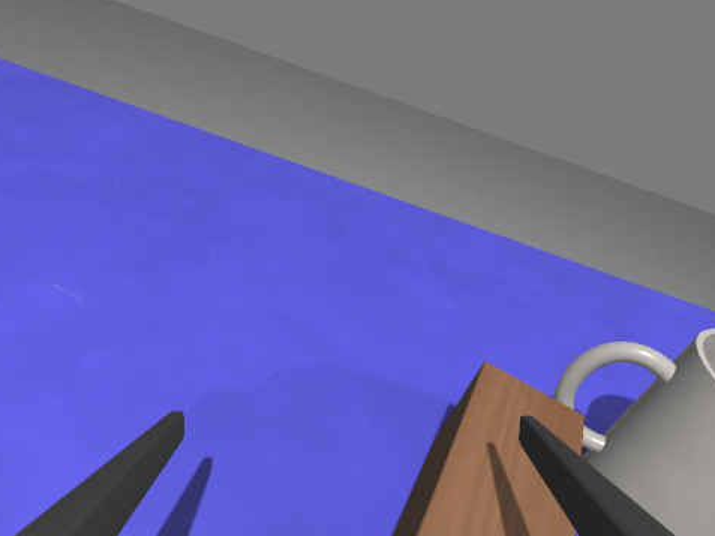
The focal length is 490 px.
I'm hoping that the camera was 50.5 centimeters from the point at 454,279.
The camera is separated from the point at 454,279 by 40.8 centimeters.
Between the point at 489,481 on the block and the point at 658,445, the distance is 10.2 centimeters.
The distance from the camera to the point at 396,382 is 29.2 centimeters.
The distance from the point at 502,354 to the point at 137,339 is 23.7 centimeters.
